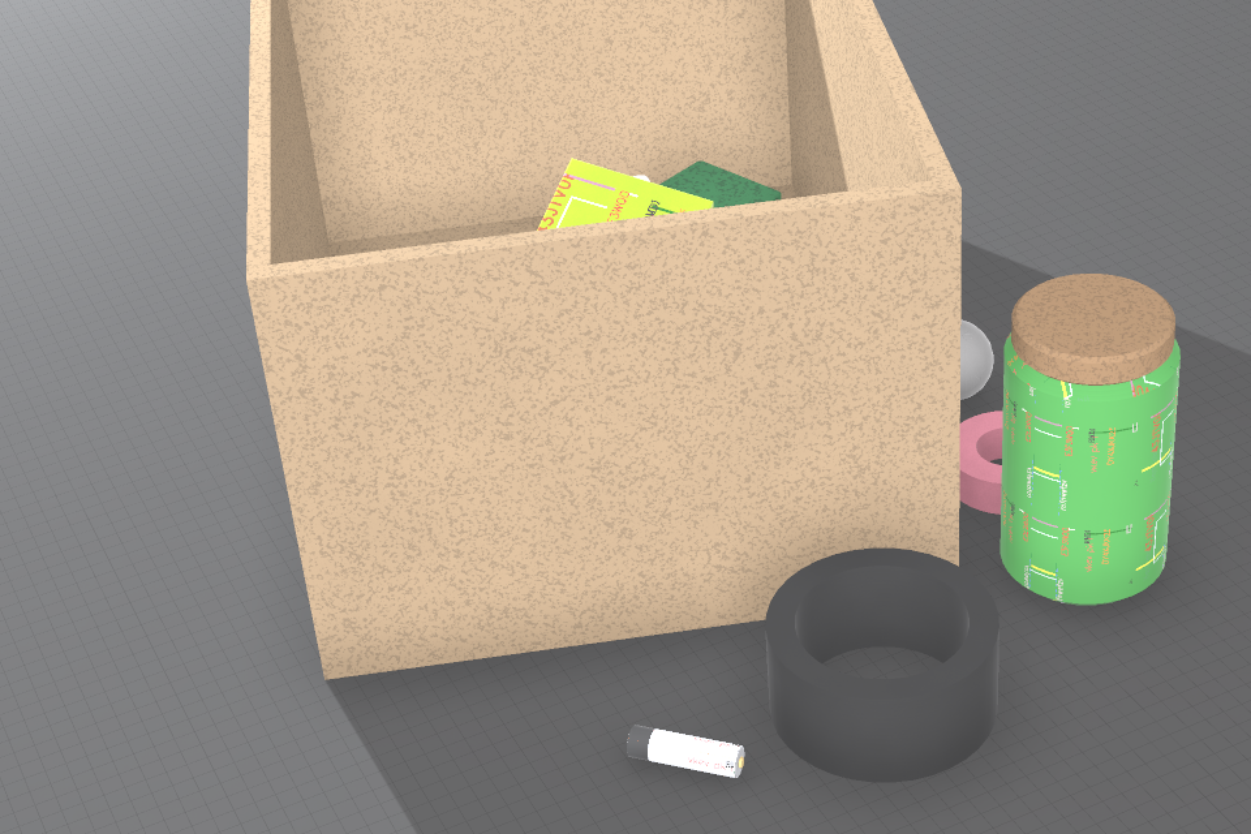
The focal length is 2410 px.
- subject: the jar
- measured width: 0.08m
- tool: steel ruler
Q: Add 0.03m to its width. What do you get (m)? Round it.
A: That would be 0.11m.
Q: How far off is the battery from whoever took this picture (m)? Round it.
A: It's 1.11m away.
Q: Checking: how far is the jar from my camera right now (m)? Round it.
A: The camera is 1.12m from the jar.
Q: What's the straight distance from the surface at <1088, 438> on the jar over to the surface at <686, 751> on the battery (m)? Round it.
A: I get 0.24m.
